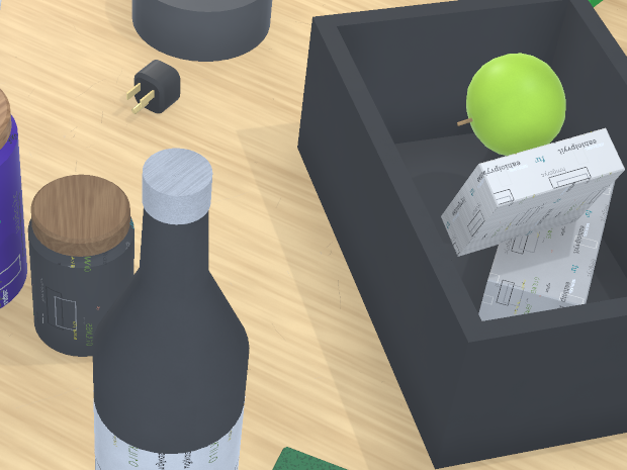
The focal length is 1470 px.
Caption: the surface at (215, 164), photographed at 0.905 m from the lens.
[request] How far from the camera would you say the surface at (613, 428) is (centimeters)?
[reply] Depth: 77.9 centimetres.
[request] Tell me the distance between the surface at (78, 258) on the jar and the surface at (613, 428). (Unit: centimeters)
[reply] 29.4 centimetres
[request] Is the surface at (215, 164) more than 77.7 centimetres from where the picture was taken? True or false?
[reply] True.
